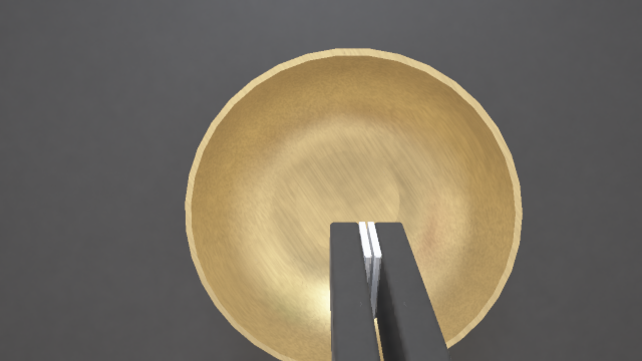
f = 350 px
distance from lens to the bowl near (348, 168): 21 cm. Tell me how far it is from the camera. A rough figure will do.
21 cm
